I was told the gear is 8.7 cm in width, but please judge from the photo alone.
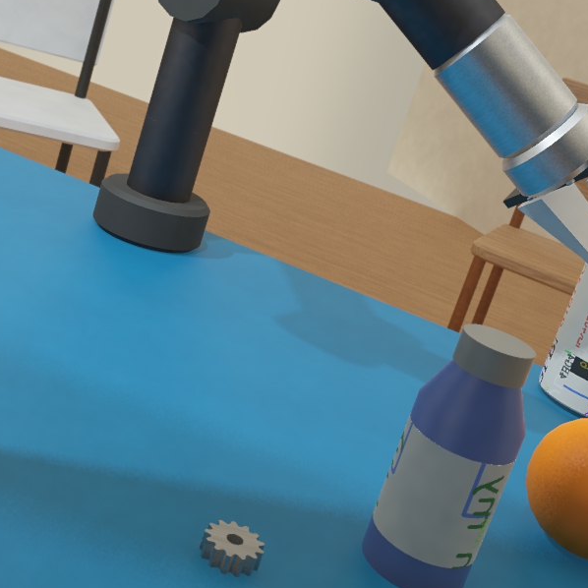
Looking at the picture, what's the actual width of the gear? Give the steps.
Distance from the camera: about 36.5 cm
Opposite edges: (202, 539), (260, 558)
Size in the image = sqrt((260 - 202)^2 + (558 - 539)^2) = 61 px
Focal length: about 960 px
Real size = distance from the camera * size in the image / focal length = 36.5 * 61 / 960 = 2.3 cm
